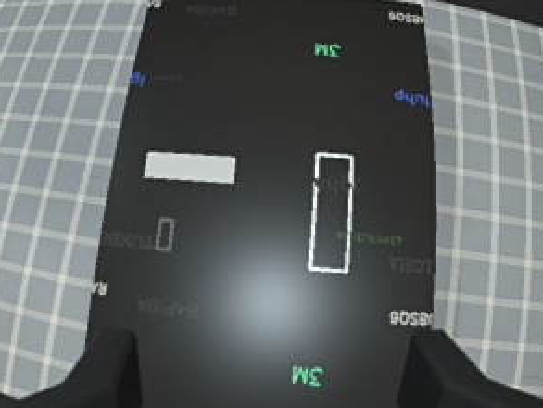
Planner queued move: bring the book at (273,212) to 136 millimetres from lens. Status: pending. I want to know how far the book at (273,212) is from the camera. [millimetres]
172 millimetres
